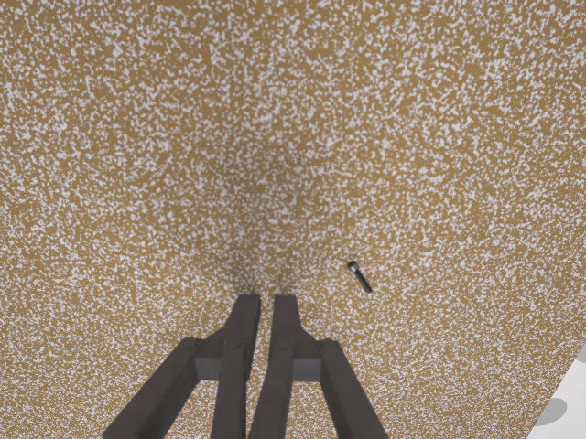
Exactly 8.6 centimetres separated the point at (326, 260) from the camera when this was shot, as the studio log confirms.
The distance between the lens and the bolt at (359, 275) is 8.5 centimetres.
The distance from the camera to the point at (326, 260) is 8.6 centimetres.
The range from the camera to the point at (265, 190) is 7.7 centimetres.
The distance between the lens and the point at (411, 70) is 6.6 centimetres.
